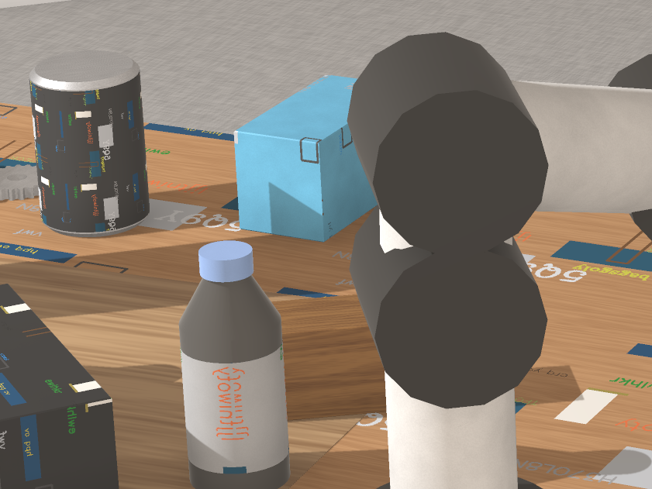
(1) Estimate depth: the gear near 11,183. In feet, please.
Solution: 8.2
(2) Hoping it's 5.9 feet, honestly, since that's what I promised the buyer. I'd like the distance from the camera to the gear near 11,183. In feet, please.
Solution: 8.2
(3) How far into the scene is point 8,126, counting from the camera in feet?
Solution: 8.6
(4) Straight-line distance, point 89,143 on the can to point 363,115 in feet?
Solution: 1.9
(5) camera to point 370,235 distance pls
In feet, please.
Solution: 6.1
